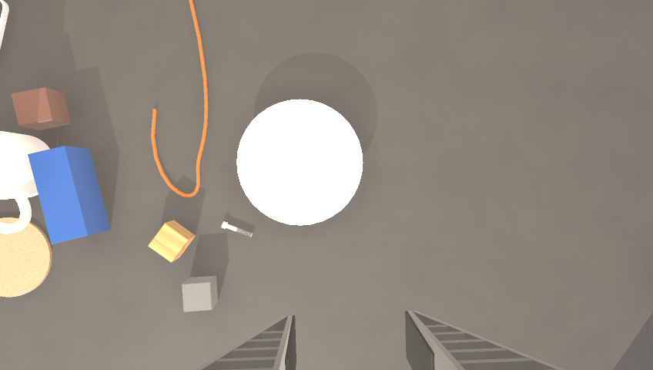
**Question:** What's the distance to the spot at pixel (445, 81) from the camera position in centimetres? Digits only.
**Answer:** 47

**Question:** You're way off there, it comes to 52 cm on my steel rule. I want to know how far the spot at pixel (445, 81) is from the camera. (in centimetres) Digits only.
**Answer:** 52

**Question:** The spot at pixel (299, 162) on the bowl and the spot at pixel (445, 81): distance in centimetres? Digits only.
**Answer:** 21.3

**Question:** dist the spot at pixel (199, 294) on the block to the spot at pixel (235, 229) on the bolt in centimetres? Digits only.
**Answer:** 8.5

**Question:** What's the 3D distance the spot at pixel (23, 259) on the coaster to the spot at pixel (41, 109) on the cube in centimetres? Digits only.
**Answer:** 18.5

